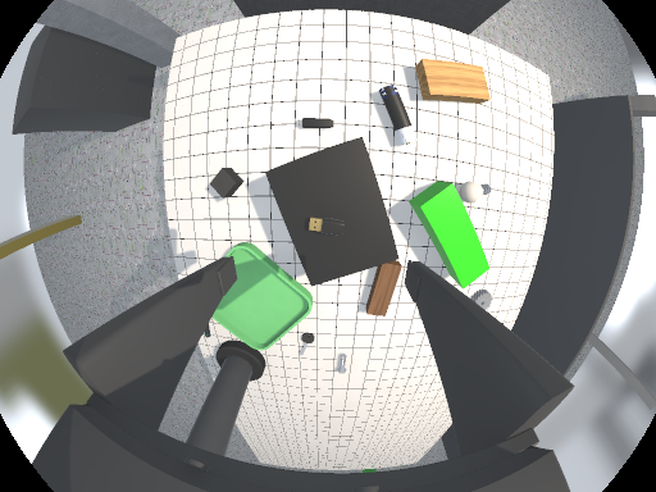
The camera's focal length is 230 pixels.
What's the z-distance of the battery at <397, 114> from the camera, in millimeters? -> 214 mm
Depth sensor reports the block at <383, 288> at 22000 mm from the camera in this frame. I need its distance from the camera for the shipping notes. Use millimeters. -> Roughly 285 mm. The 22000 mm figure must have the wrong number or unit.
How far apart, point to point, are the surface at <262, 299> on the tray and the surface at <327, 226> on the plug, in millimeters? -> 163 mm
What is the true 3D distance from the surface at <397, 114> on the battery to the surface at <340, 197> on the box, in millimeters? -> 117 mm
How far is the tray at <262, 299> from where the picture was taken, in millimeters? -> 311 mm
